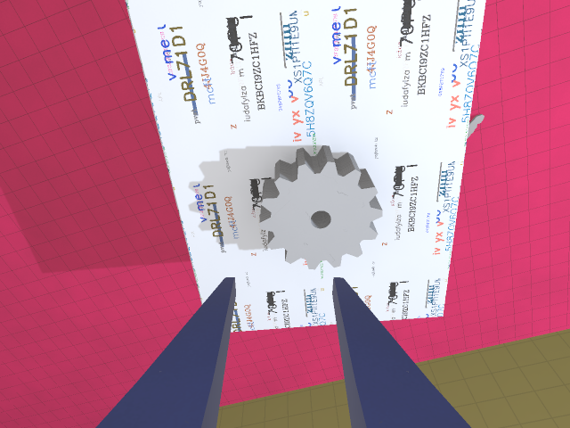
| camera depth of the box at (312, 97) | 172 mm |
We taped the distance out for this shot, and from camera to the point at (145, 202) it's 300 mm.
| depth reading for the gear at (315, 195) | 171 mm |
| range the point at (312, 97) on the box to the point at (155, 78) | 68 mm |
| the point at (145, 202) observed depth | 300 mm |
